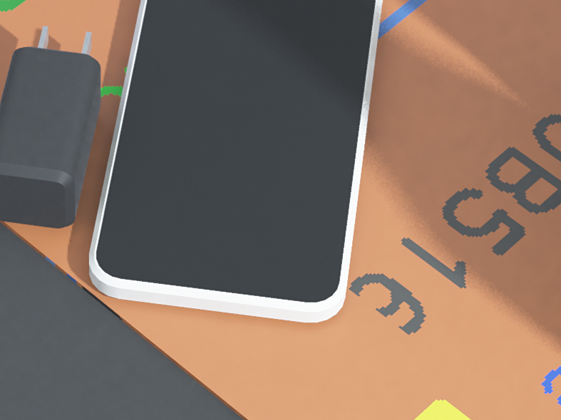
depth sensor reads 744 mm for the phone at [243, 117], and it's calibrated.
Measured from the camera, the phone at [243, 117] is 744 mm away.
